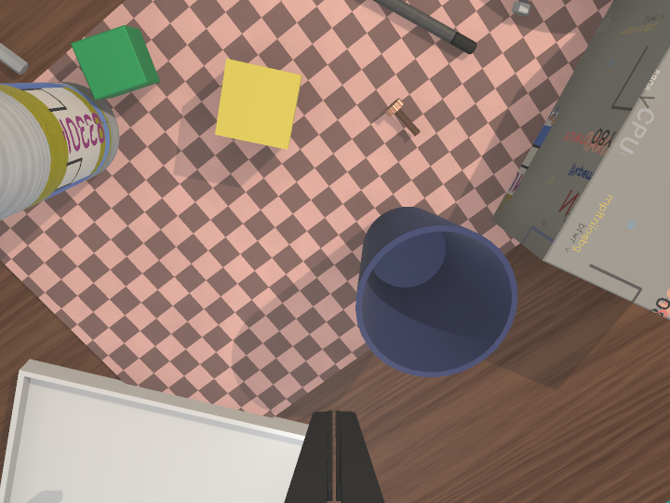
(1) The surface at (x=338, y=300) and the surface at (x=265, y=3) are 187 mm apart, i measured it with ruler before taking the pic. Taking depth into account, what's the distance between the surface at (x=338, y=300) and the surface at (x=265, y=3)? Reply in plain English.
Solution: 187 mm
